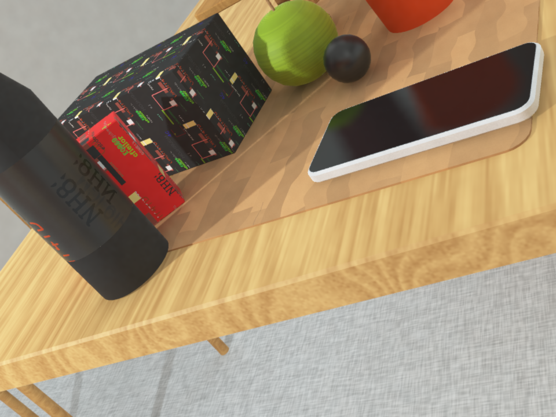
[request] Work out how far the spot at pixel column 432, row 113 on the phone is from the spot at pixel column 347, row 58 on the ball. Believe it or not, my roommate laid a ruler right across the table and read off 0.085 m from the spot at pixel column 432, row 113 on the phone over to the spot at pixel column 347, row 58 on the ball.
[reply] 0.085 m.
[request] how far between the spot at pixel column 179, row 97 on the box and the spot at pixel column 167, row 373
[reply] 1.13 m.
